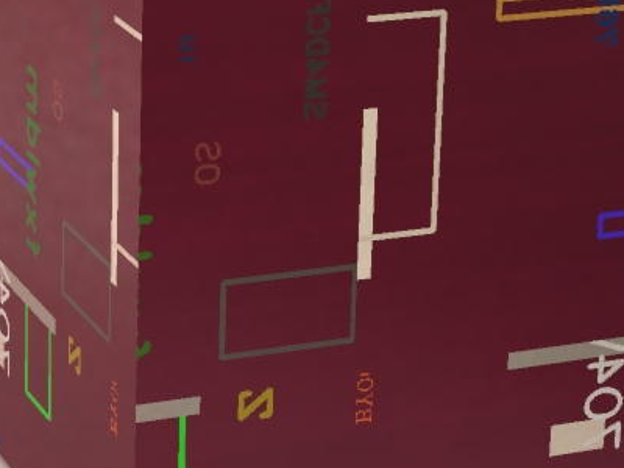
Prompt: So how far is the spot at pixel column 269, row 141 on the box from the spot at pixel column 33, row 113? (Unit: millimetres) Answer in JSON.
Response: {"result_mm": 34}

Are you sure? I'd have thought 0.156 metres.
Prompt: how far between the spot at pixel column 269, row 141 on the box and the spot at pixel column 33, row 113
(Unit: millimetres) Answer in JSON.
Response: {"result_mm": 34}

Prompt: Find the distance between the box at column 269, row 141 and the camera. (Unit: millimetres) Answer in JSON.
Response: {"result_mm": 269}

